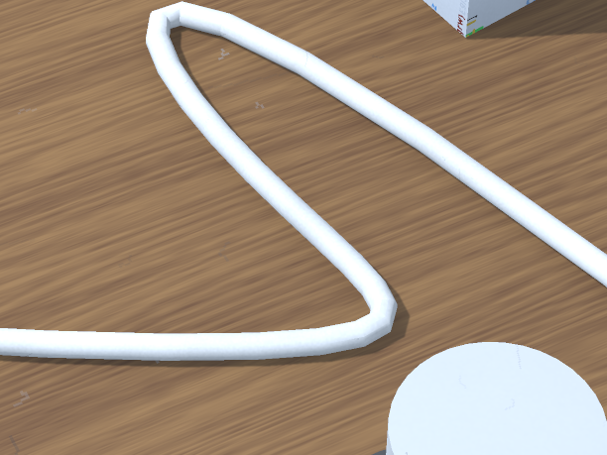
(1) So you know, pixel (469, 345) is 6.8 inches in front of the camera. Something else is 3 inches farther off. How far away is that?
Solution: 9.8 inches
